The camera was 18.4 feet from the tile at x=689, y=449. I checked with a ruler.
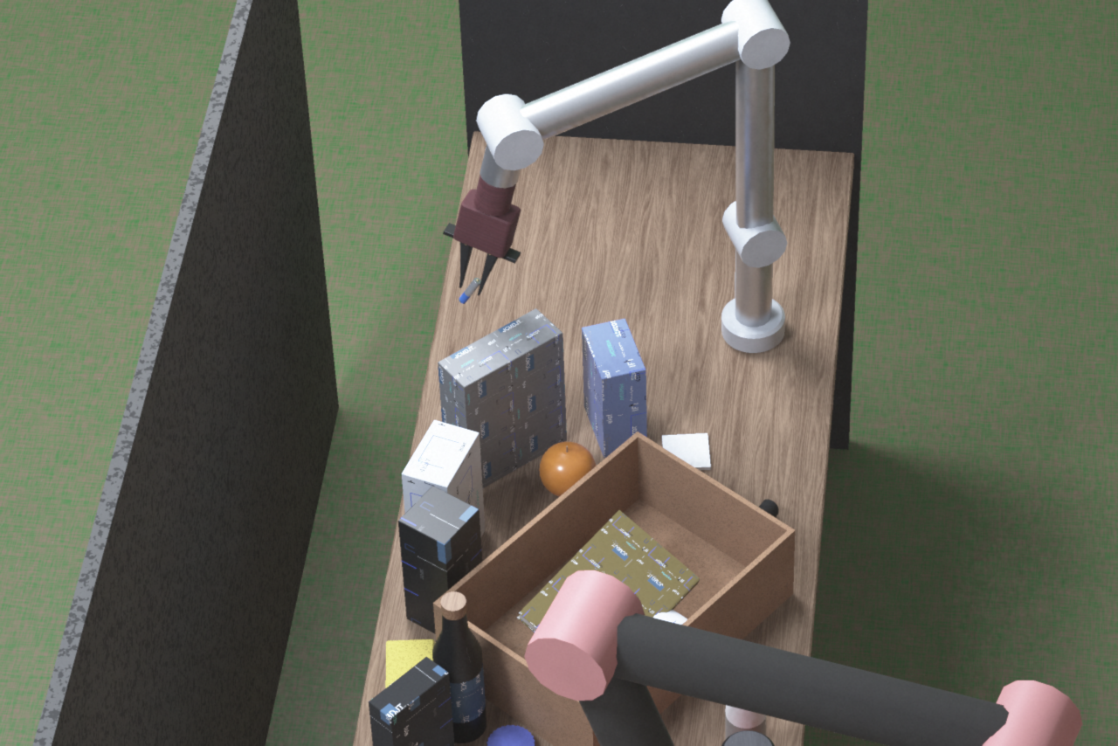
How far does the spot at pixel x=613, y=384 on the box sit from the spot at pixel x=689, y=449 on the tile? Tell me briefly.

I get 0.6 feet.

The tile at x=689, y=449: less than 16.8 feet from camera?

Nope.

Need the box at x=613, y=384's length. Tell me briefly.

It's 0.6 feet long.

